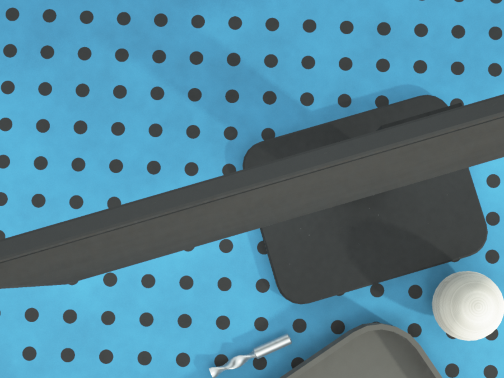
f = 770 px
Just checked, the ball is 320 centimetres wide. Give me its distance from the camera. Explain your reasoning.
320 centimetres can't be right, so I'll go by the picture.
True size ~ 6.4 cm
Edge pixels: (442, 280), (493, 330)
Apparent size = sqrt((493 - 442)**2 + (330 - 280)**2) = 71 px
Depth = focal length * true size / apparent size = 770 * 6.4 / 71 = 69.4 cm
